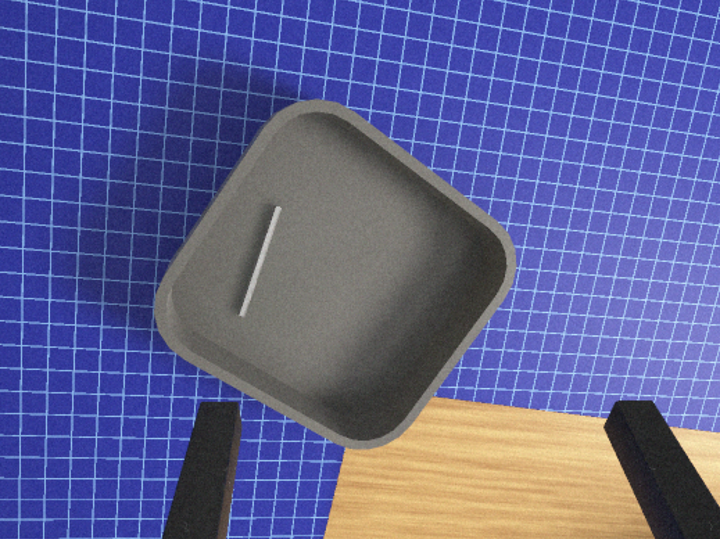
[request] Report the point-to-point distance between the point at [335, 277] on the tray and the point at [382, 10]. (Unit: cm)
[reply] 11 cm
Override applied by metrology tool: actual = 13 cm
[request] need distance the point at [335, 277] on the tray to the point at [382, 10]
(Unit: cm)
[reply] 13 cm
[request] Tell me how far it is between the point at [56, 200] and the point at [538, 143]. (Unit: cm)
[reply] 23.9 cm
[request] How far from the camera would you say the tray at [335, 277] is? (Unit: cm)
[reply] 28.7 cm
